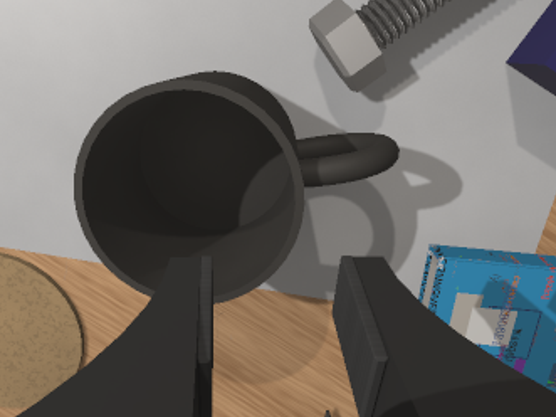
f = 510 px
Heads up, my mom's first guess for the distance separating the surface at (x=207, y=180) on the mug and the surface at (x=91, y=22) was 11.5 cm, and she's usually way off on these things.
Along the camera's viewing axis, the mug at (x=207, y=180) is 24.3 cm out.
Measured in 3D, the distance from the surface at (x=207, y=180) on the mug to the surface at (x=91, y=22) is 8.8 cm.
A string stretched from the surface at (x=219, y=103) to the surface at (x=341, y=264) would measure 15.9 cm.
